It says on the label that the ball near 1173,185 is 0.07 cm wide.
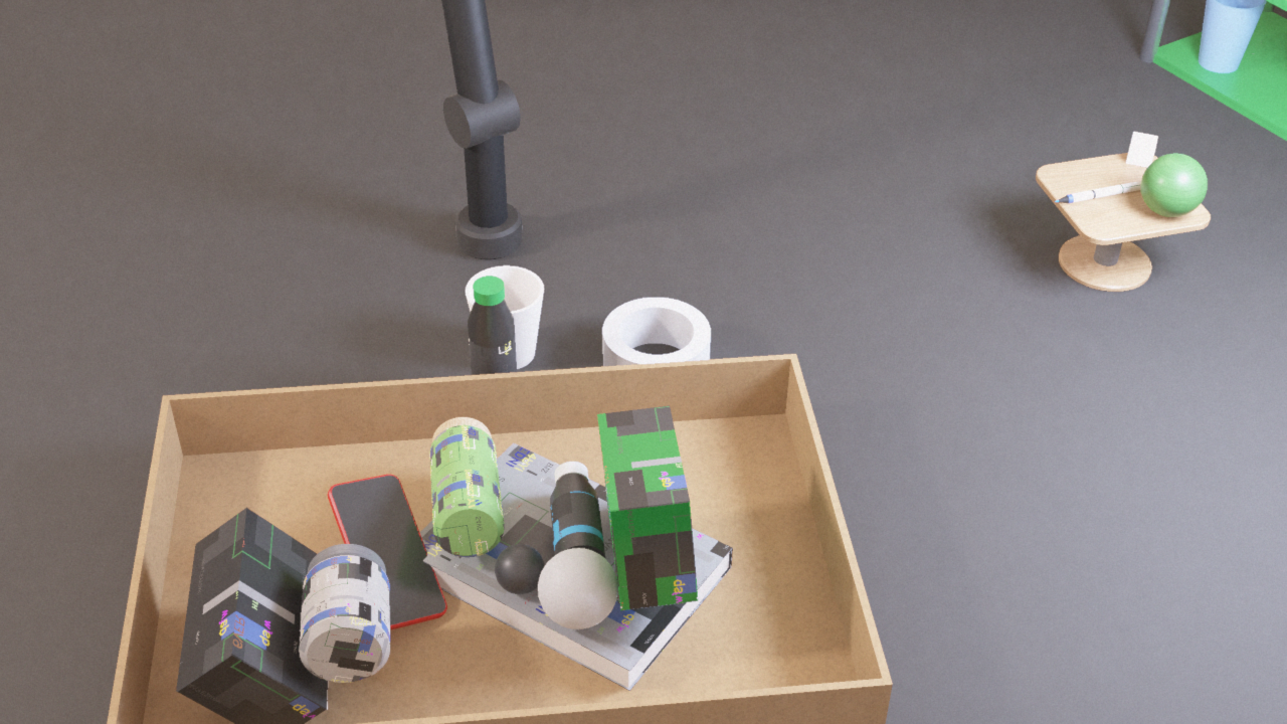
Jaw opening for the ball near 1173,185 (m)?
0.07 cm can't be right. It looks like about 0.07 meters.

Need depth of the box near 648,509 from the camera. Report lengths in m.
Its depth is about 1.26 meters.

